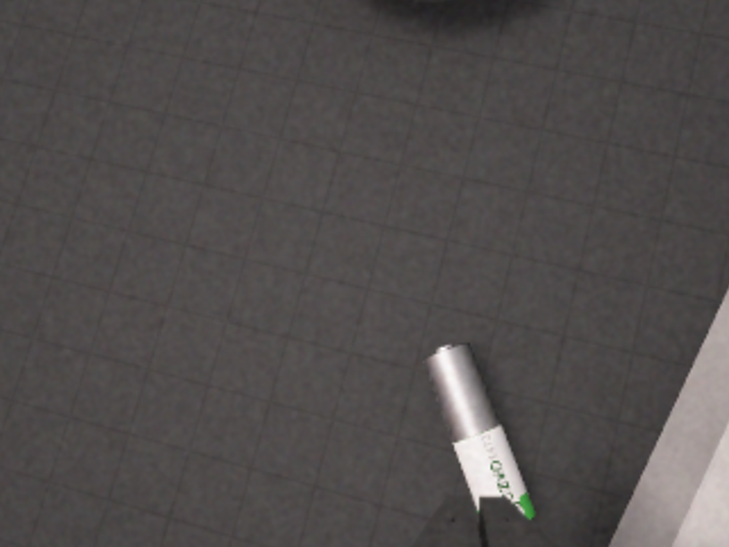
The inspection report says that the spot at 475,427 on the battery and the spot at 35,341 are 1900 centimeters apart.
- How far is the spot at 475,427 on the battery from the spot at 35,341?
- Roughly 14.1 centimeters. The 1900 centimeters figure must have the wrong number or unit.
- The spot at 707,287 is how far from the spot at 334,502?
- They're about 12.4 centimeters apart.
